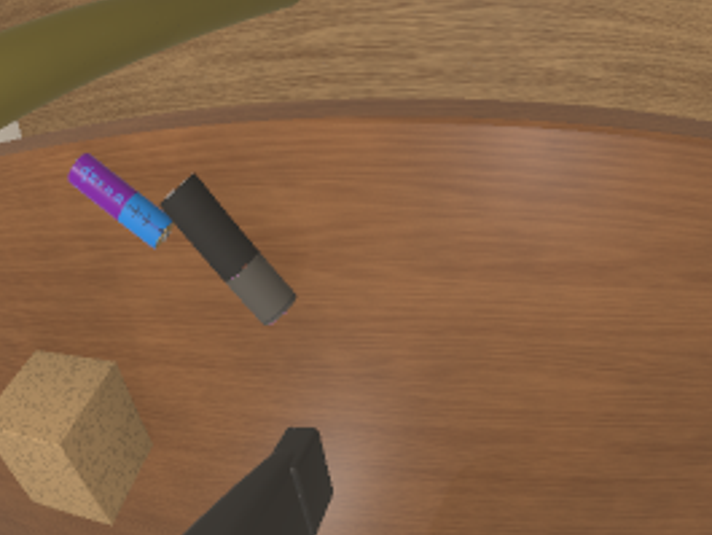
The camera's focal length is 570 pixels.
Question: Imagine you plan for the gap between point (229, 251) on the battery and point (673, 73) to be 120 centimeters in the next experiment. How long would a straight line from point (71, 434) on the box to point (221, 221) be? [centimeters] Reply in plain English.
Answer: In the real scene, point (71, 434) on the box and point (221, 221) are separated by 13.7 centimeters, point to point.

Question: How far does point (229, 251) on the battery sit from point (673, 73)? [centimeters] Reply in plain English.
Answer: A string stretched from point (229, 251) on the battery to point (673, 73) would measure 104.7 centimeters.

